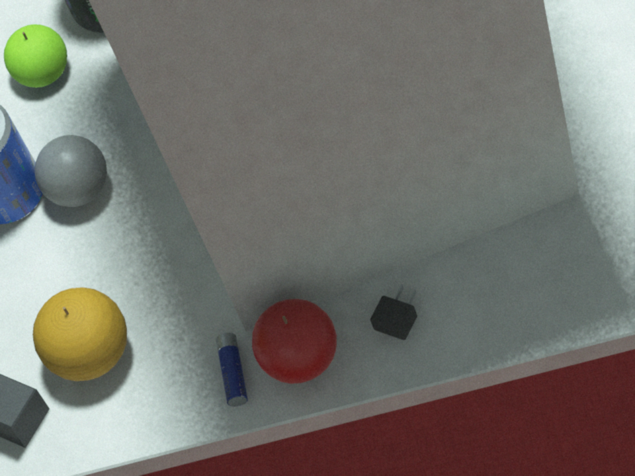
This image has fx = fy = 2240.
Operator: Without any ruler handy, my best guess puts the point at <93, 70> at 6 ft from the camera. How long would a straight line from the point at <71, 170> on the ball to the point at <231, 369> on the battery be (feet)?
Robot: 0.8 ft.
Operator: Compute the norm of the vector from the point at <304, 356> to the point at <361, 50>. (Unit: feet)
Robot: 1 ft.
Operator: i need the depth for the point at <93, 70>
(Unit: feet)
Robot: 7.1 ft.
